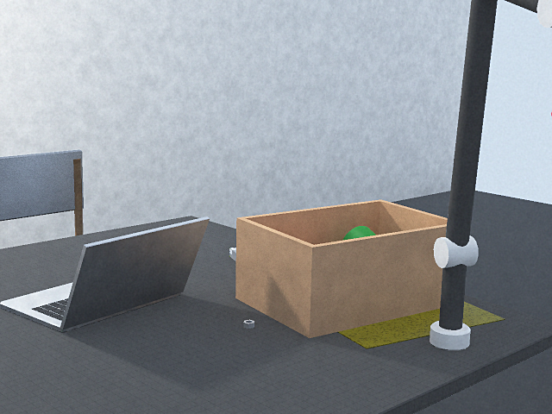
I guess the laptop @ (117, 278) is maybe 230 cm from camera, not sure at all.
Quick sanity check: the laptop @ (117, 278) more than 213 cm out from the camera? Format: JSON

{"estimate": false}

